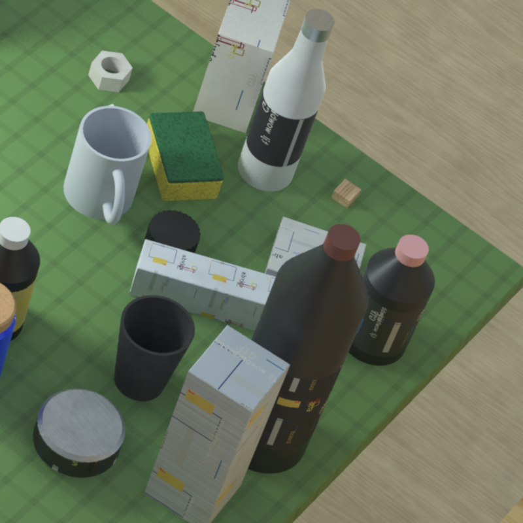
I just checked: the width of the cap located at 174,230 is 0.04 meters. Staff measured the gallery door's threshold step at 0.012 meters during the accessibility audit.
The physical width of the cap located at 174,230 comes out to 0.04 meters.
